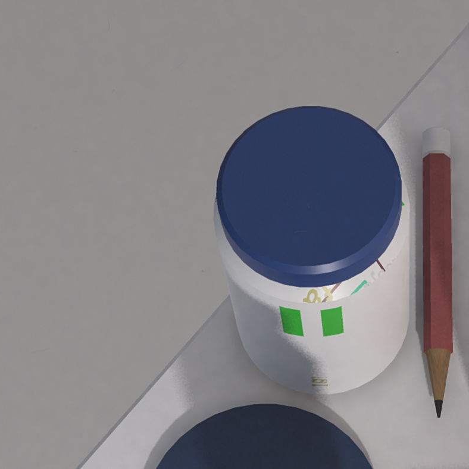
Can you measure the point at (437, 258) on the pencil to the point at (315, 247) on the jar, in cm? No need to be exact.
12
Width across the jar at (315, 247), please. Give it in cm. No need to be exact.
6
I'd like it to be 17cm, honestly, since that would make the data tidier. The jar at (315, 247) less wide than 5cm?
no
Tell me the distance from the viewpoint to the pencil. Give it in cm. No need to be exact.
69
